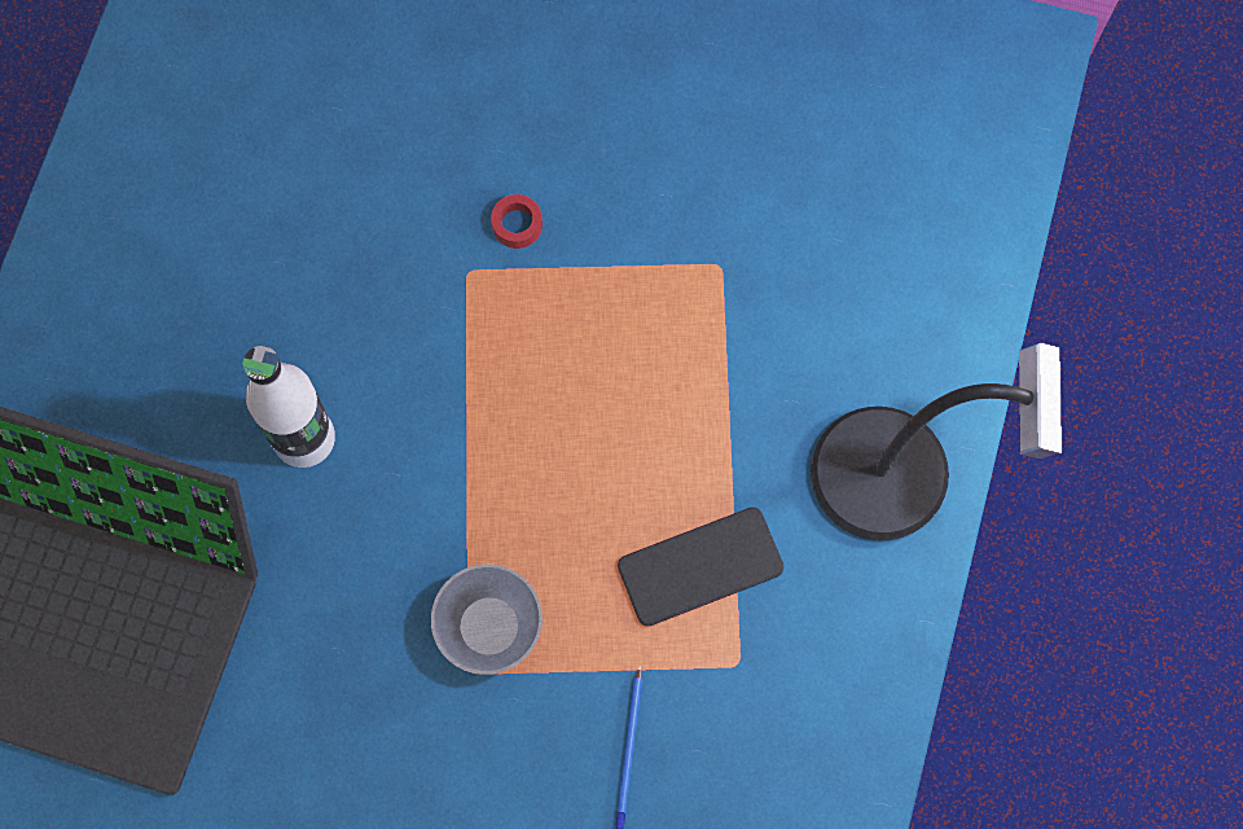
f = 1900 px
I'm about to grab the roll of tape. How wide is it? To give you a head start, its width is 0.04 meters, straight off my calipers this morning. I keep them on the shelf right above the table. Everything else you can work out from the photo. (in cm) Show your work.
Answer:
True span ≈ 4.0 cm (as stated)
Answer: 4.0 cm
